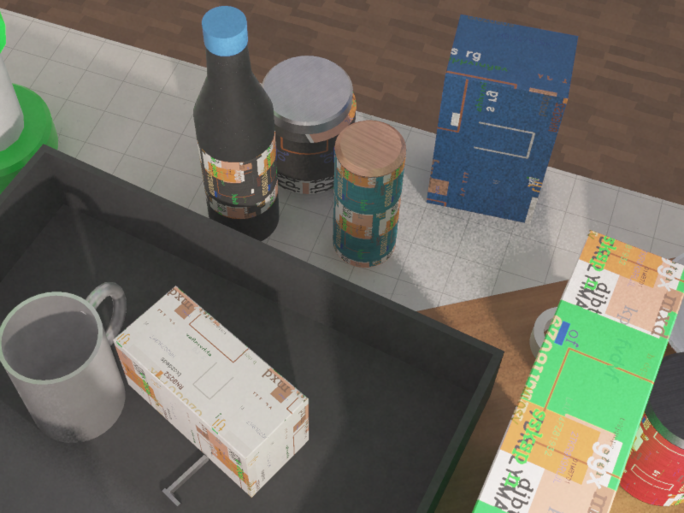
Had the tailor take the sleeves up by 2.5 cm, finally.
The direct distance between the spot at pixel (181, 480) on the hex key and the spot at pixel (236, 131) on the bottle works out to 25.7 cm.
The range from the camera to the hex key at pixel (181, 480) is 77.6 cm.
